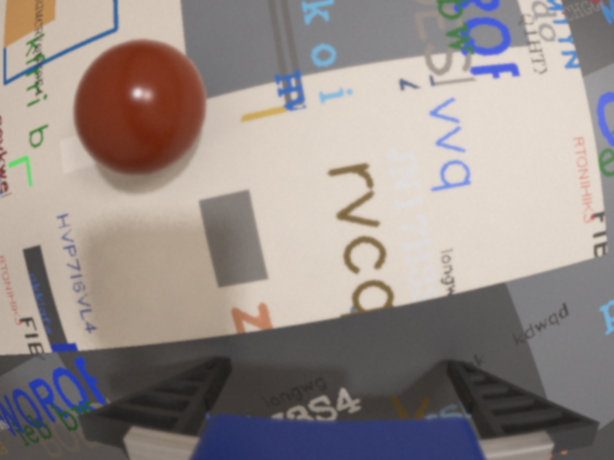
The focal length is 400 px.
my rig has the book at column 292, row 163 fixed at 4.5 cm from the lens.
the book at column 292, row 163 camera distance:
4.5 cm
